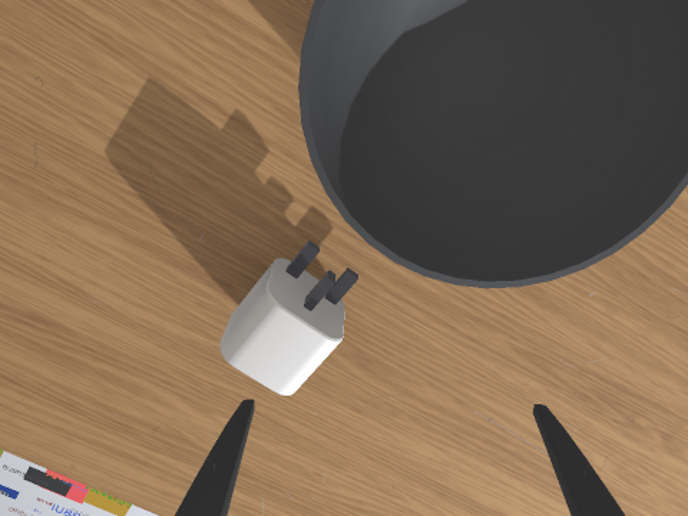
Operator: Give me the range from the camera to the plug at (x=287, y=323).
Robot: 0.237m
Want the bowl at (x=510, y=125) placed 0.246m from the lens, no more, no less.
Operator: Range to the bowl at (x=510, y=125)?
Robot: 0.241m
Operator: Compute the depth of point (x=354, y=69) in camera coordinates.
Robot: 0.22m
